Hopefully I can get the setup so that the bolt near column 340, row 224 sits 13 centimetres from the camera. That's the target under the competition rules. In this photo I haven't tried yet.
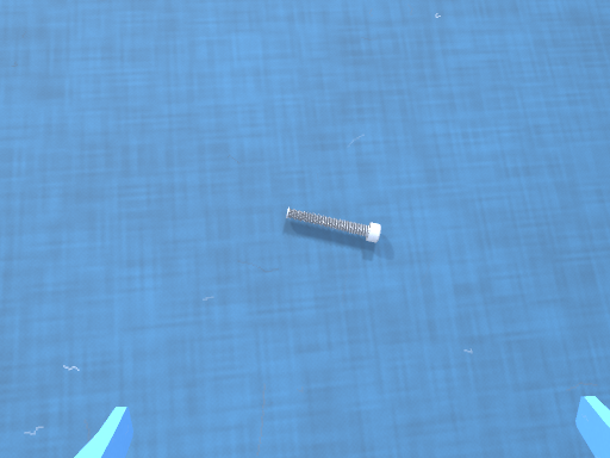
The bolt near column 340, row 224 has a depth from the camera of 21.1 centimetres.
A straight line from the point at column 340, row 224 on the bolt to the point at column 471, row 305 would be 6.3 centimetres long.
